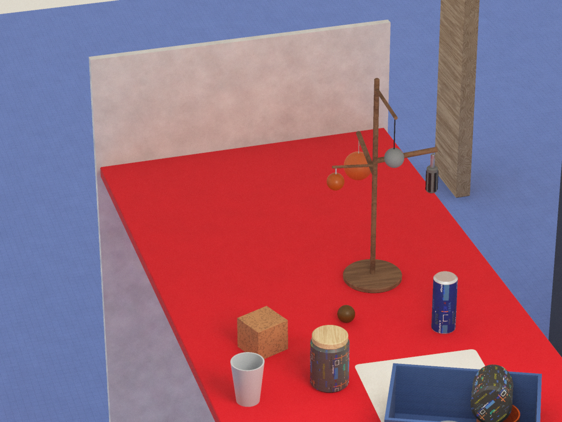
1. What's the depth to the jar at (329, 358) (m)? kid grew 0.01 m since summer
4.02
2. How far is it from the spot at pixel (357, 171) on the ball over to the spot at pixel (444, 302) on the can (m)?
0.43
